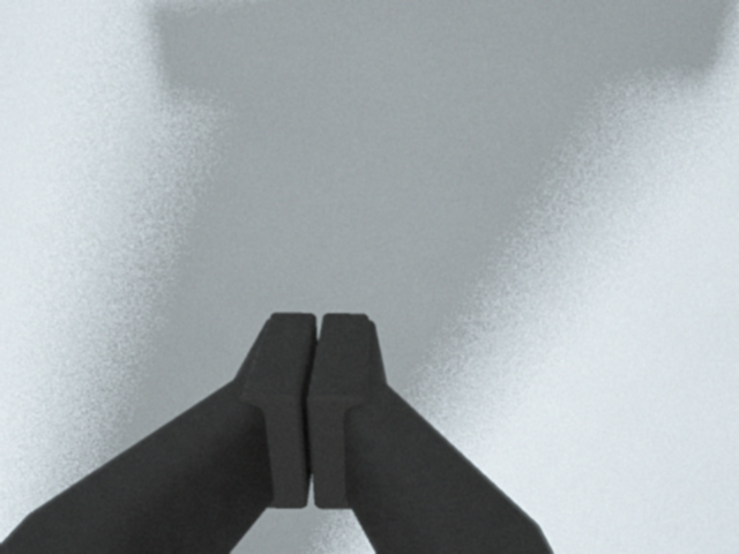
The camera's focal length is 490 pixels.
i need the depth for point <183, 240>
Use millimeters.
~143 mm
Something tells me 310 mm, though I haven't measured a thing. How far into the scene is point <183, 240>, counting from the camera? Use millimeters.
~143 mm
